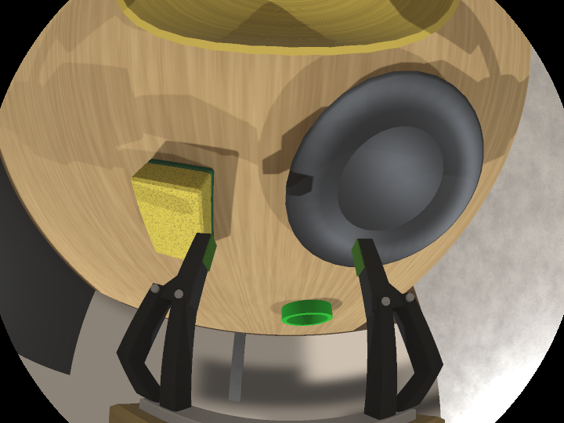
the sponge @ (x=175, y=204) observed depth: 11.3 cm
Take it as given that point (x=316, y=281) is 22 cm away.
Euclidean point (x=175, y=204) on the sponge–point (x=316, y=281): 18.5 cm
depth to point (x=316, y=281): 22 cm
